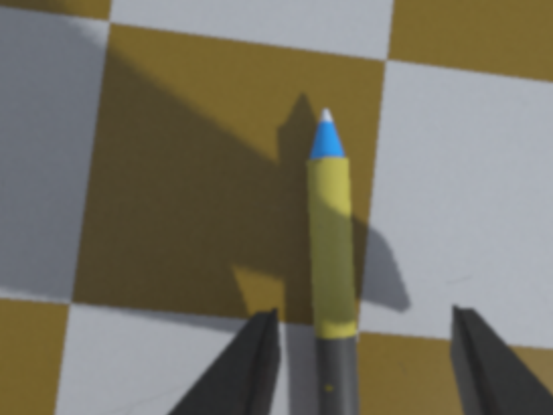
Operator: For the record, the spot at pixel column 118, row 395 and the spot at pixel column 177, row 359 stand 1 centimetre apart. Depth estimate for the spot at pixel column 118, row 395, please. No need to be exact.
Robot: About 10 centimetres.
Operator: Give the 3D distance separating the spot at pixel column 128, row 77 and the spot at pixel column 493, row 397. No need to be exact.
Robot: About 7 centimetres.
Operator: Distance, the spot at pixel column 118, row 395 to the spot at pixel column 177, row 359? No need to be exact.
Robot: 1 centimetre.
